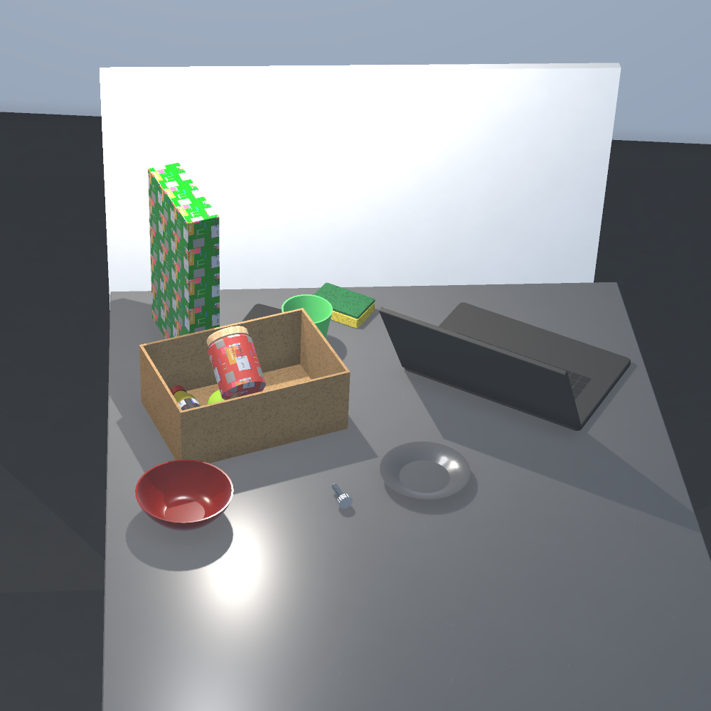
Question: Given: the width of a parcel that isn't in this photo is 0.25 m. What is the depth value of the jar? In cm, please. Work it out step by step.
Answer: Real size ≈ 7.7 cm
Endpoints: (213, 368), (257, 355)
Apparent size = √((257 - 213)² + (368 - 355)²) = 46 px
Focal length ≈ 2020 px
Depth = focal length · real size / apparent size = 2020 · 7.7 / 46 = 338.1 cm
